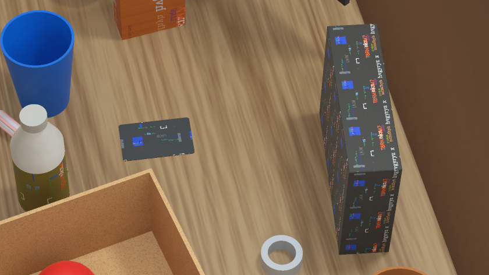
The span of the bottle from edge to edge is 6 cm.
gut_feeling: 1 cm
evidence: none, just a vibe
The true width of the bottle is 6 cm.
